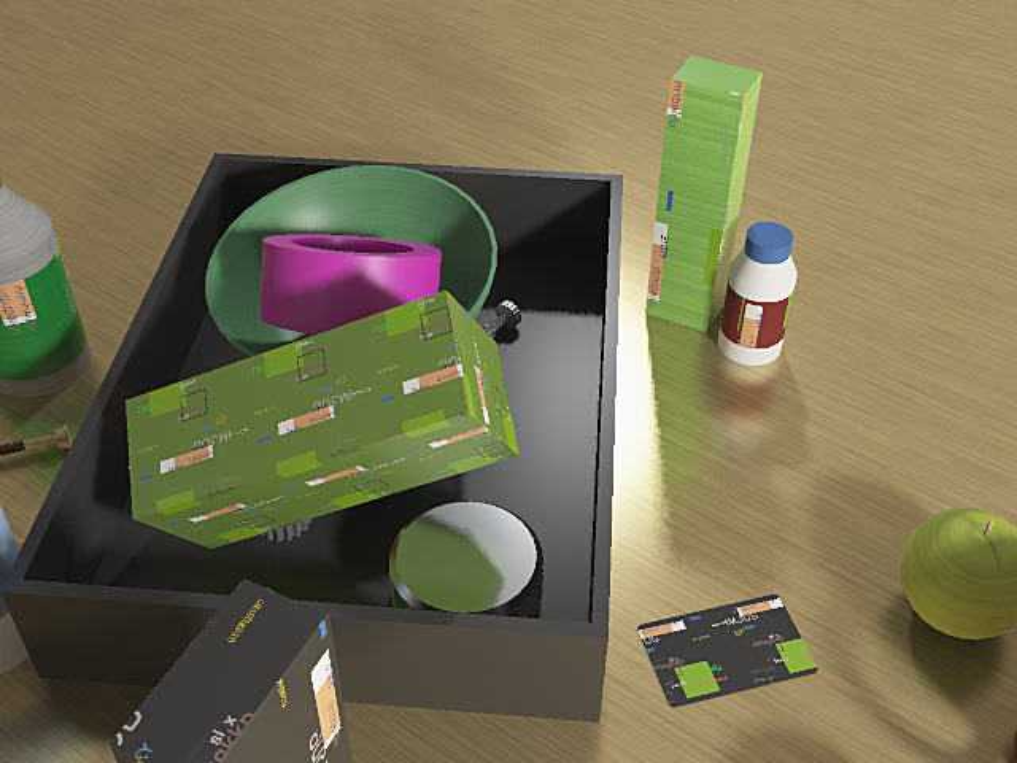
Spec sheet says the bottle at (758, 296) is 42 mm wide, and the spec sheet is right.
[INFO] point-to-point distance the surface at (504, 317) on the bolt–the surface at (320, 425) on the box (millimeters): 249
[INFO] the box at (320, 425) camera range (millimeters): 613
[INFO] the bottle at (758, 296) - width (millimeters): 42
